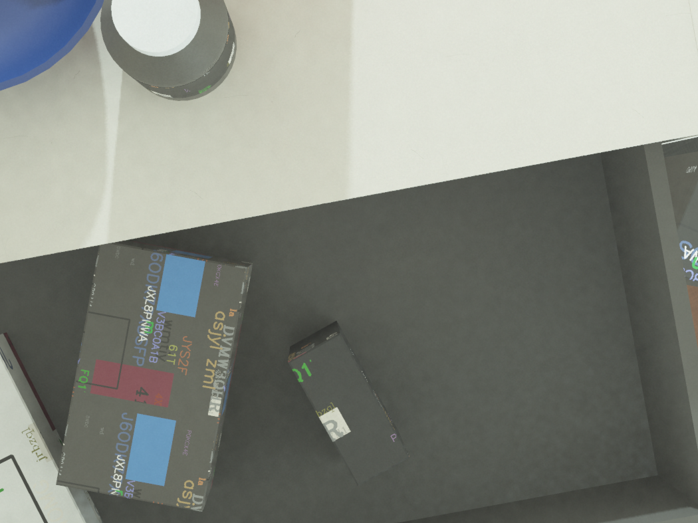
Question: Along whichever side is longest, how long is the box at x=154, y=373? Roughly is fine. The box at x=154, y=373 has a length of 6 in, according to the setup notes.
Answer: 6 in

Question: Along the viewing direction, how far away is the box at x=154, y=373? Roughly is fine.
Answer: 34 in

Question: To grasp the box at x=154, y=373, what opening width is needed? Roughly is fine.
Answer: 4 in

